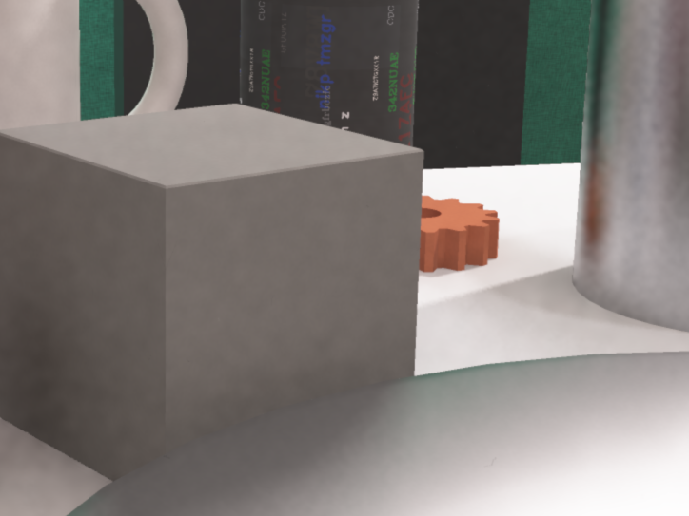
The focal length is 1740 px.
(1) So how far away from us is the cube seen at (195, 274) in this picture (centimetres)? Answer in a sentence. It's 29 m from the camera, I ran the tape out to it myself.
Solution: About 29.3 centimeters, going by the photo. Is 29 m a typo?
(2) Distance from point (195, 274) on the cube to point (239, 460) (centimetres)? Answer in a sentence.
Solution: The distance is about 3.4 centimeters.
